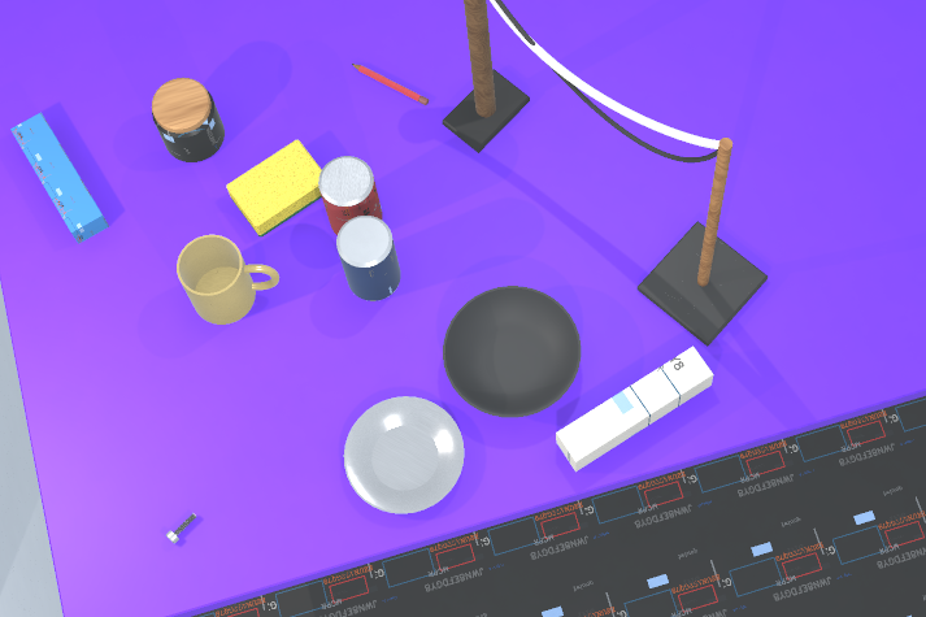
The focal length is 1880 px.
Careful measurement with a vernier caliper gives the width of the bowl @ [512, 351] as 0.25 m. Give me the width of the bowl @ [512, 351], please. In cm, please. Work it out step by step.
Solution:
Real size ≈ 25.0 cm (as stated)
So the width is 25.0 cm.
